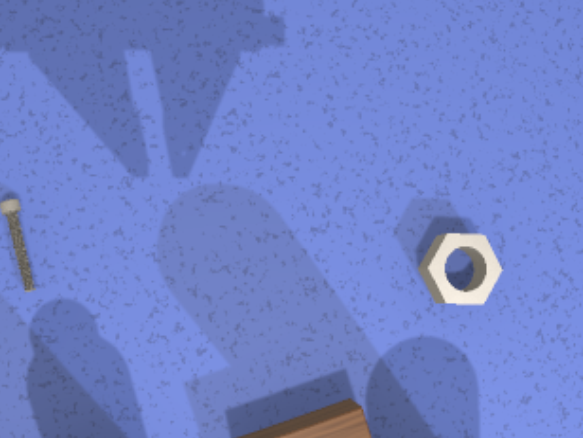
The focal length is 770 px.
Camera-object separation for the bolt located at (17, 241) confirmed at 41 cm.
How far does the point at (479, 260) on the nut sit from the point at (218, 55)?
19.2 cm
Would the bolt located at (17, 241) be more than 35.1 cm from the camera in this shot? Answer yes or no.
Yes
